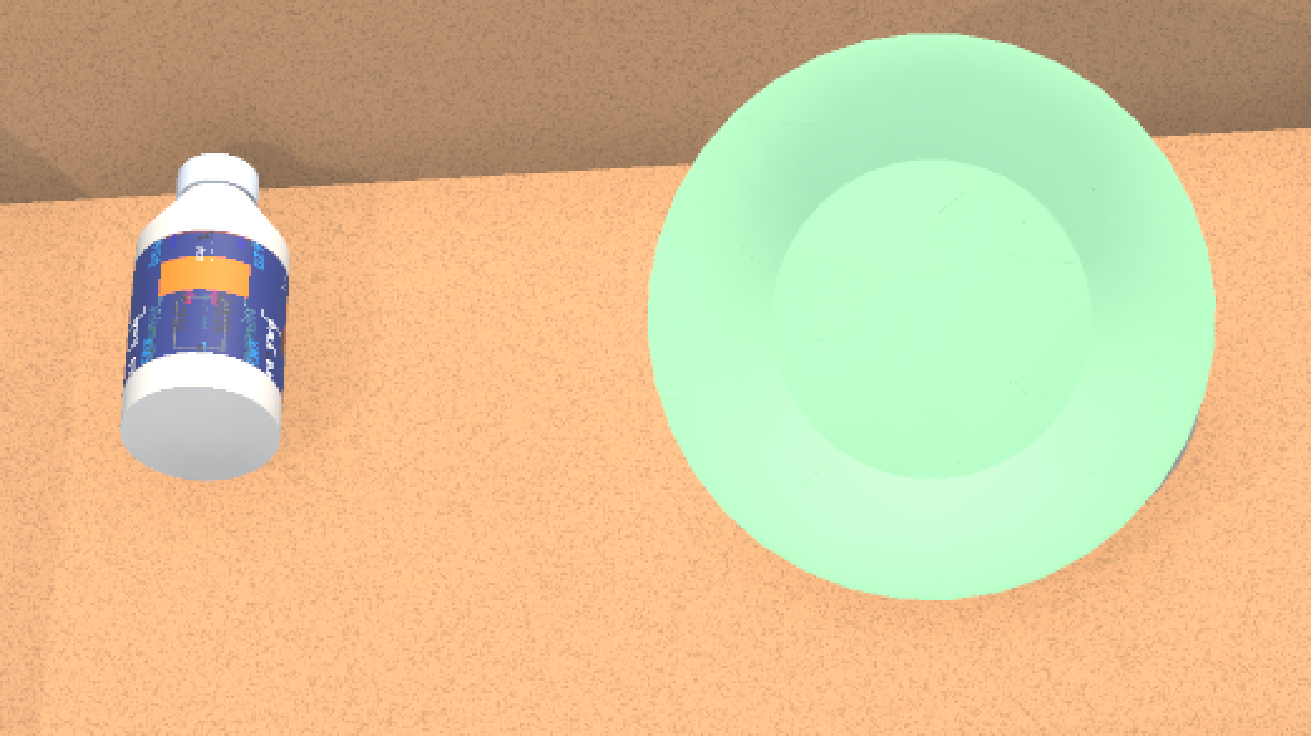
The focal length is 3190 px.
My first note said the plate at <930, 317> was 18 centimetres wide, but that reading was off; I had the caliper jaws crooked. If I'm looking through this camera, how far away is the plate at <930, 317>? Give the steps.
Physical span: about 19.7 cm
Edges: (649, 316), (1214, 316)
Apparent span = 1214 - 649 = 565 px
Depth = focal length * physical span / apparent span = 3190 * 19.7 / 565 = 111.2 cm
